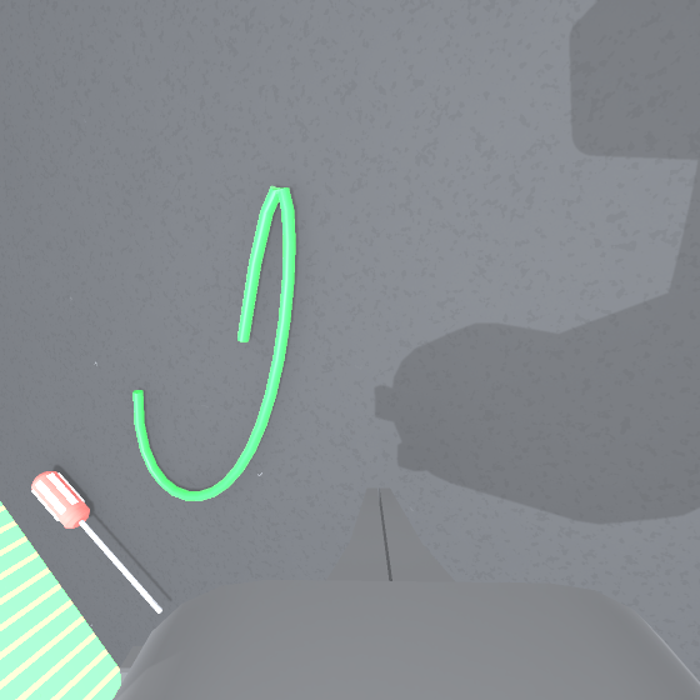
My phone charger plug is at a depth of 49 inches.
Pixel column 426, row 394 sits 6.6 inches from the camera.
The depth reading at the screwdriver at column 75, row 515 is 10.9 inches.
